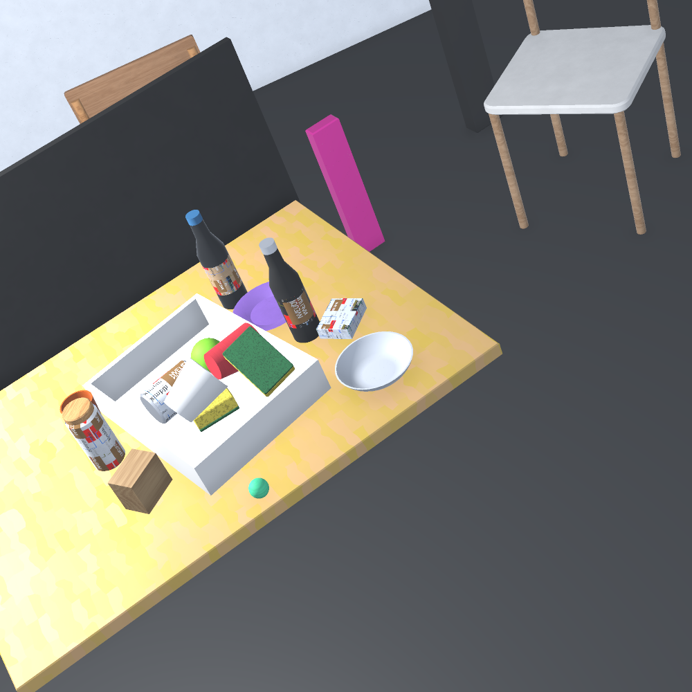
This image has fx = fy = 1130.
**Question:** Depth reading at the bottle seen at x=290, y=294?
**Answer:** The depth of the bottle seen at x=290, y=294 is 7 ft.

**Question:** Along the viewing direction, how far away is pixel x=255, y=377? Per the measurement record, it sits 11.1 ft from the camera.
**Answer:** In camera coordinates, pixel x=255, y=377 has a depth of 11.1 ft.

